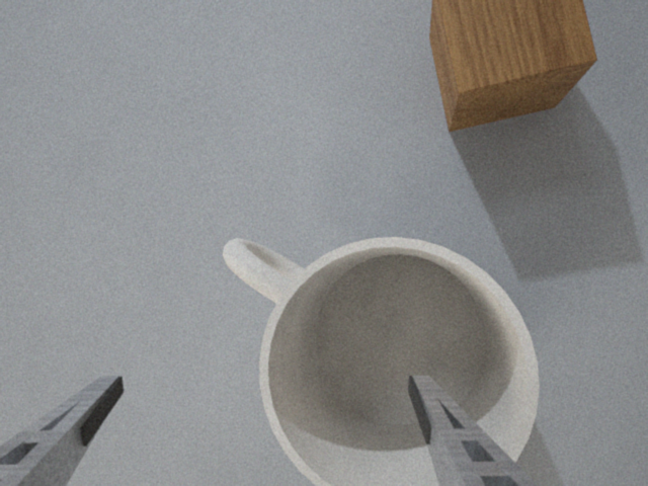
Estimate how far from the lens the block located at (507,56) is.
About 16 cm
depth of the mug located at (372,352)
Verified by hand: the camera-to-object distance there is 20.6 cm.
20.6 cm
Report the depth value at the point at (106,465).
About 23.4 cm
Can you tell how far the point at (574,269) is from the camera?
About 19.5 cm
